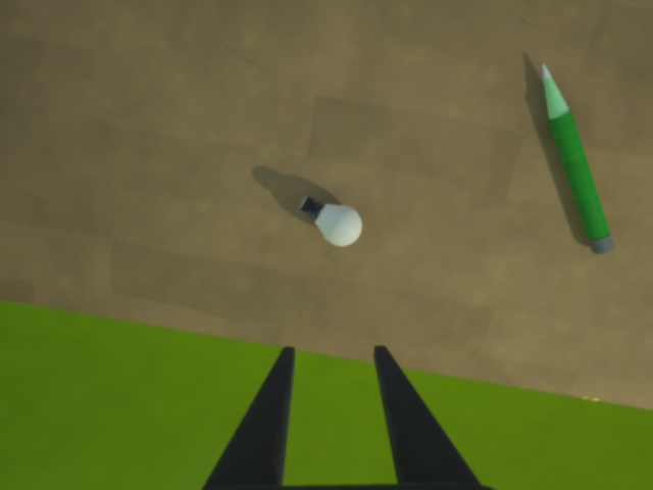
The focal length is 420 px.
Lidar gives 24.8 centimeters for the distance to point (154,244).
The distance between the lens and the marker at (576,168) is 22.2 centimeters.
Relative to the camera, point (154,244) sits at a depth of 24.8 centimeters.
